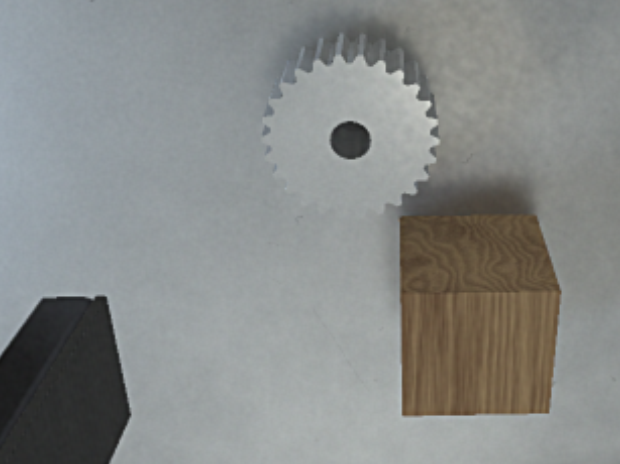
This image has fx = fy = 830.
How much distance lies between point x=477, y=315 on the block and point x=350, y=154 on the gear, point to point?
About 50 millimeters
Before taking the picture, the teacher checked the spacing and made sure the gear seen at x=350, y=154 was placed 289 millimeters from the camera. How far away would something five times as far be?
1445 millimeters
